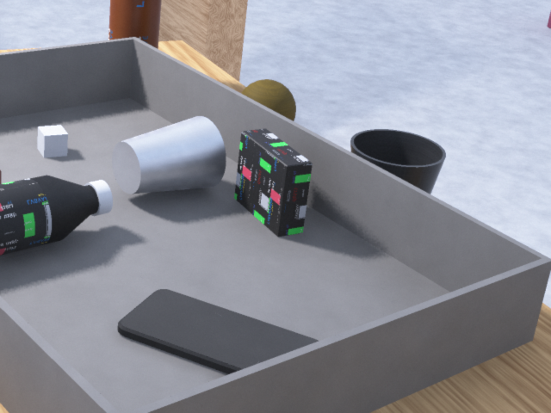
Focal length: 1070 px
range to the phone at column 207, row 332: 80.7 cm
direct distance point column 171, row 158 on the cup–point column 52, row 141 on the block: 15.4 cm
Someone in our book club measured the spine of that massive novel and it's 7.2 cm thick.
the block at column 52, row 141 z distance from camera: 107.6 cm
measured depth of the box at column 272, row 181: 97.4 cm
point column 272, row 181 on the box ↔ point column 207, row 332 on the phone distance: 21 cm
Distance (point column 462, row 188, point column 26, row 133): 173.4 cm
